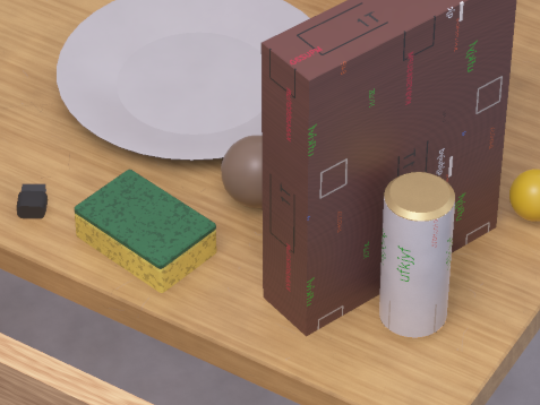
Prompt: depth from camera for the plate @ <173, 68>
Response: 2 m

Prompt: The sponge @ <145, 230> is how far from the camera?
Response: 1.8 m

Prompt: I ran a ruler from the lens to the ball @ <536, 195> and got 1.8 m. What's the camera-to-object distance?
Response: 1.8 m

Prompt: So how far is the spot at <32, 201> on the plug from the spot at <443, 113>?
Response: 0.4 m

